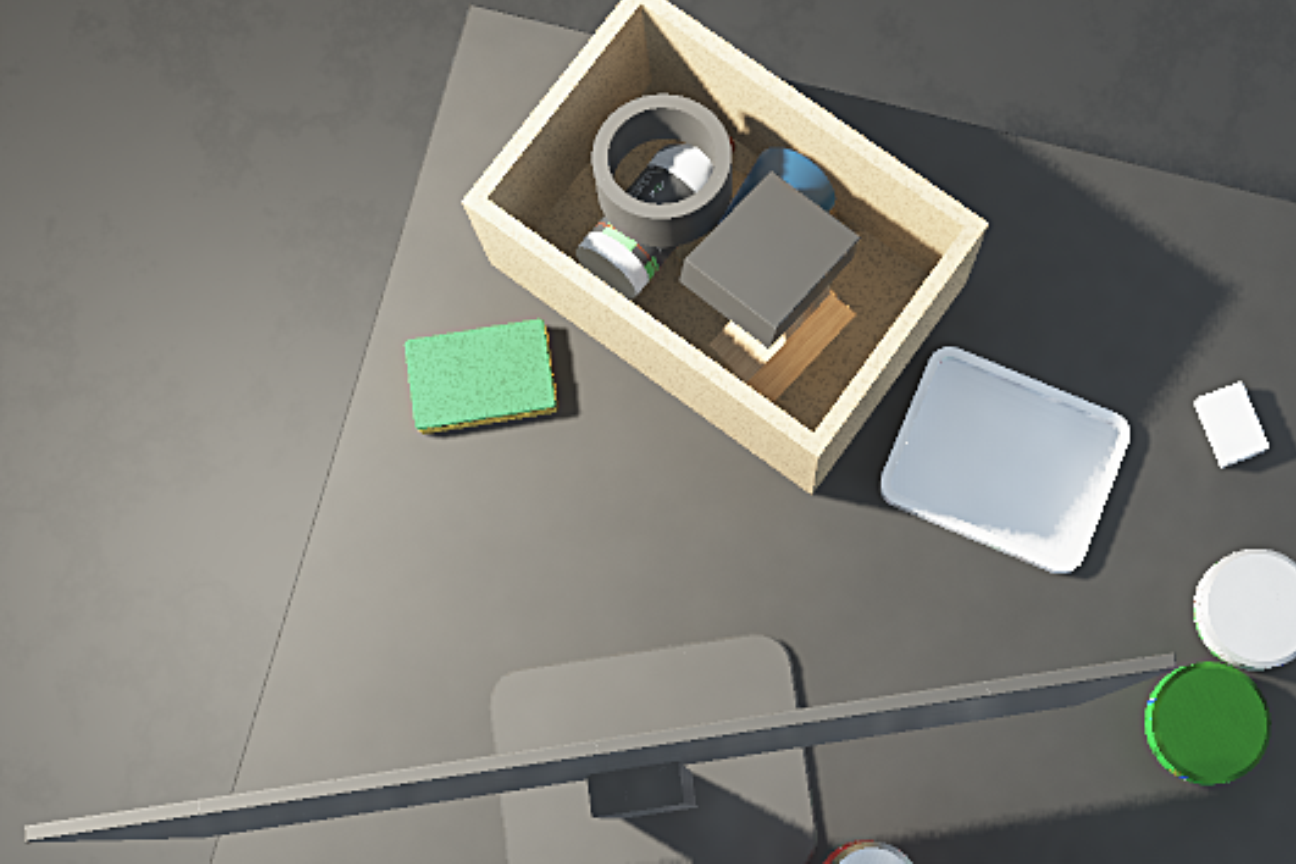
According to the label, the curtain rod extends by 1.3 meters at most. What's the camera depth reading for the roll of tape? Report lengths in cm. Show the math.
Actual size: about 9.5 cm
Endpoints: (594, 170), (730, 170)
Size in the image = 730 - 594 = 136 px
Focal length: about 2180 px
Distance from the camera = focal length * actual size / size in the image = 2180 * 9.5 / 136 = 152.3 cm
